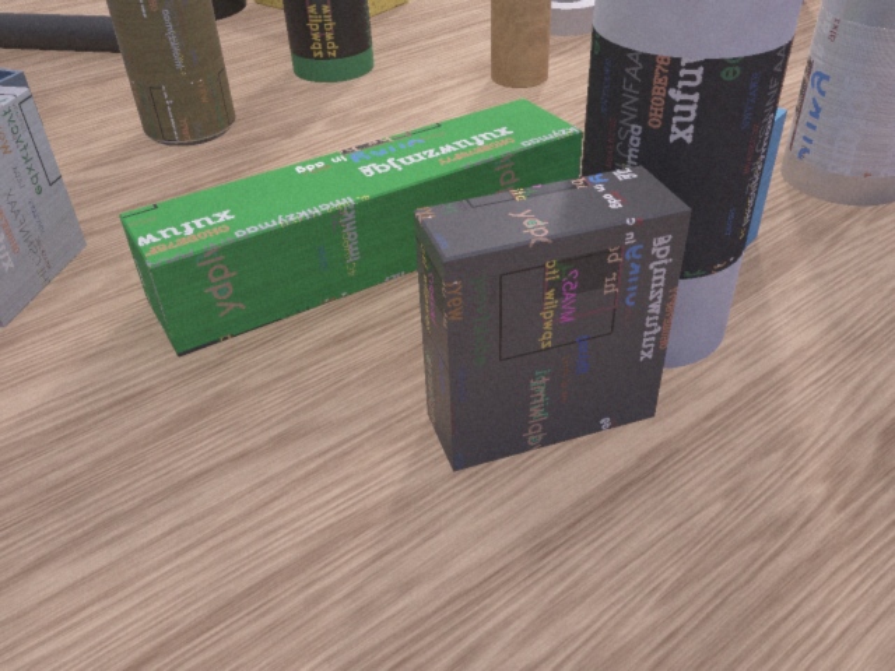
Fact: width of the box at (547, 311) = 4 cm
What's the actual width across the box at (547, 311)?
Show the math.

Real span ≈ 4.0 cm (given)
No estimate is needed, so the answer is 4.0 cm.
